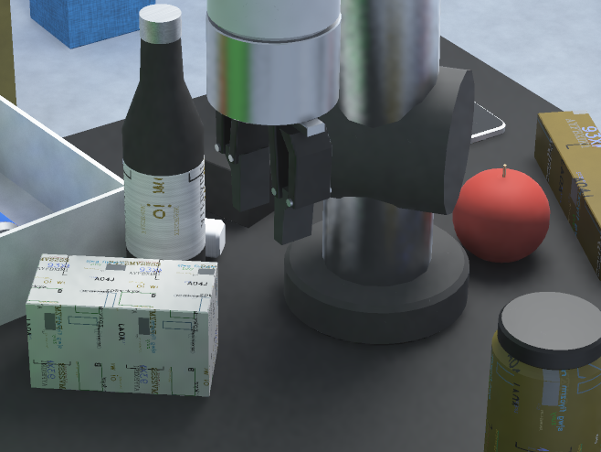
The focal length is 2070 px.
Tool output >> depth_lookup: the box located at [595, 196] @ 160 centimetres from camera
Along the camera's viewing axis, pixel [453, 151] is 144.8 centimetres out.
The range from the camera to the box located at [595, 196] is 160 centimetres.
